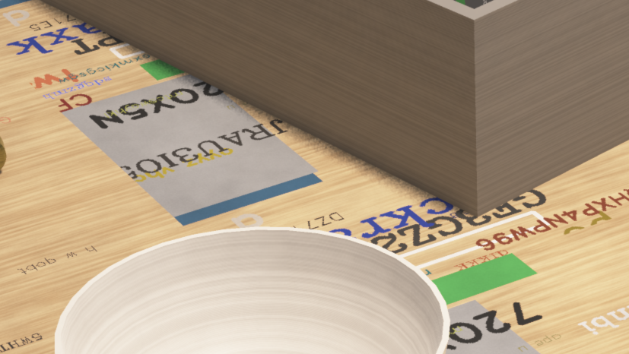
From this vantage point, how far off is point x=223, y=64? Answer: 5.3 ft, roughly.
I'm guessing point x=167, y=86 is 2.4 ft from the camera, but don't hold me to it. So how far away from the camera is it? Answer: The camera is 5.3 ft from point x=167, y=86.
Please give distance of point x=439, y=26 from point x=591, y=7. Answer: Straight line: 0.3 ft.
